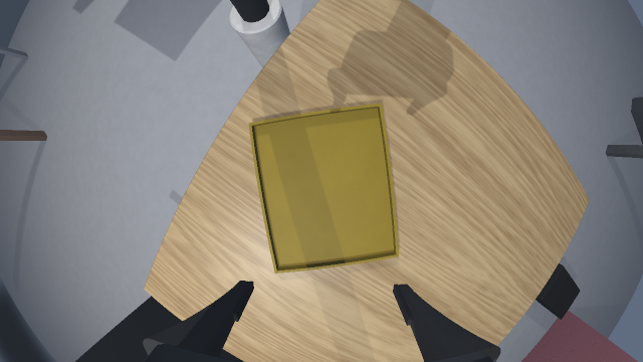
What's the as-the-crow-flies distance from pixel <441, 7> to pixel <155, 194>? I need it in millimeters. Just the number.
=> 1796
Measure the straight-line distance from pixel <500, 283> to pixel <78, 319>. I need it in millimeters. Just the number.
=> 2920
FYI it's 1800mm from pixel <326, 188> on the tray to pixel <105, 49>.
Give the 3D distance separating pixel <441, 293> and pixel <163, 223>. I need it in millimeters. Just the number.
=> 1308
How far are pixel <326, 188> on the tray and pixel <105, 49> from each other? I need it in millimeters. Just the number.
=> 1800
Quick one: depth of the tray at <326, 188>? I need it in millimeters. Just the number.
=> 382
